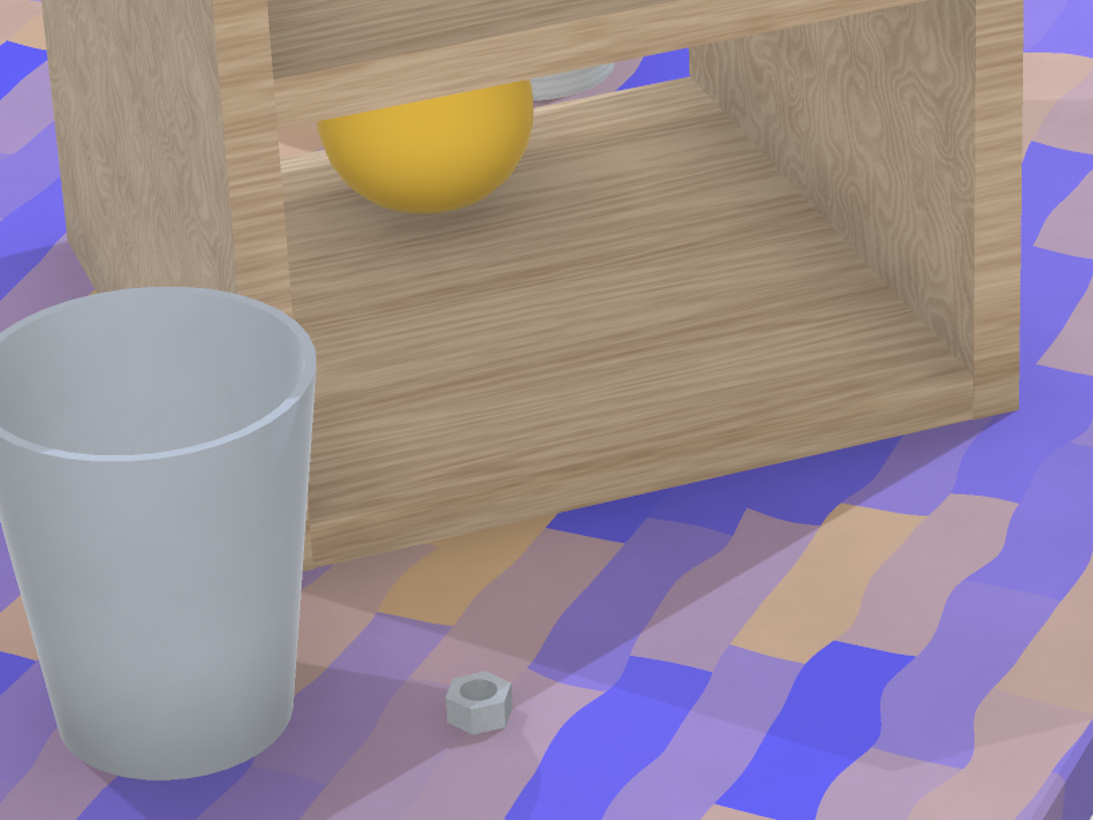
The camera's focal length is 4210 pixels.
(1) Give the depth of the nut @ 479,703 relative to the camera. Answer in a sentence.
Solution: The distance from the camera to the nut @ 479,703 is 1123 mm.
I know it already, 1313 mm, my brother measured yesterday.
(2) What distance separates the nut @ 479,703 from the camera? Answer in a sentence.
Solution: The nut @ 479,703 has a depth from the camera of 1313 mm.
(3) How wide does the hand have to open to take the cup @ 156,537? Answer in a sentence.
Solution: The true width of the cup @ 156,537 is 91 mm.
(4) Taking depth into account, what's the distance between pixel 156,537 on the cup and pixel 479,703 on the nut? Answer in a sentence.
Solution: Measured in 3D, the distance from pixel 156,537 on the cup to pixel 479,703 on the nut is 129 mm.
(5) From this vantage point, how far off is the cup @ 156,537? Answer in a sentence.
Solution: The z-distance from the camera to the cup @ 156,537 is 1248 mm.
